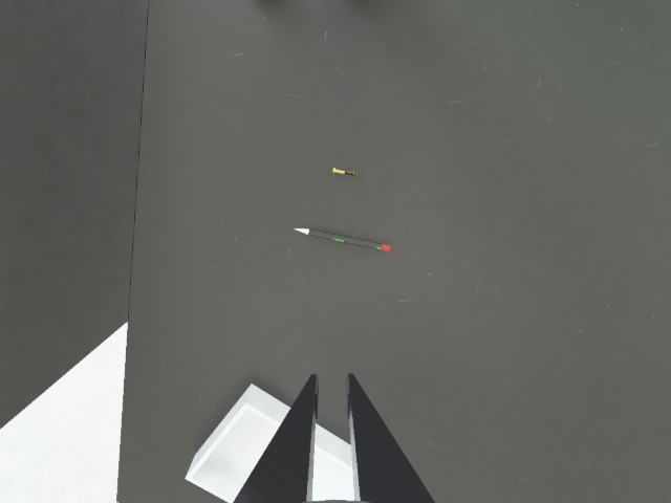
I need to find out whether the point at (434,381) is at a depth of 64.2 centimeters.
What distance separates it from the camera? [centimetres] 52.3
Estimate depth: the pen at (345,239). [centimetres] 46
